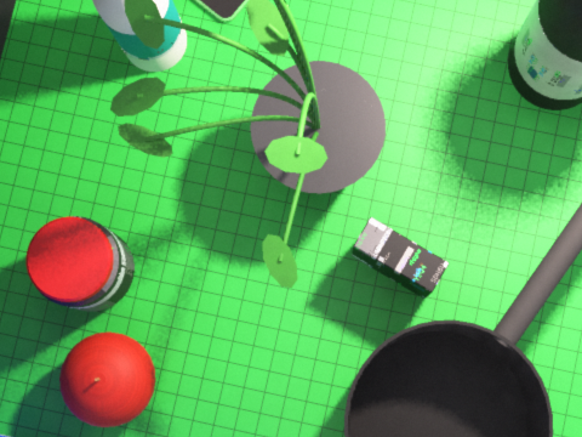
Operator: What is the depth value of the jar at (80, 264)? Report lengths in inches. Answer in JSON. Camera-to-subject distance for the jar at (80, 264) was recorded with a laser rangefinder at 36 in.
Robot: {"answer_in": 36}
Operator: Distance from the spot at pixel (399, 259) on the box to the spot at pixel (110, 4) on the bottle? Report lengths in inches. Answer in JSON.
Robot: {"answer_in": 12.3}
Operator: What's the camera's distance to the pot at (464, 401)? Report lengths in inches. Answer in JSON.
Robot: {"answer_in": 38.6}
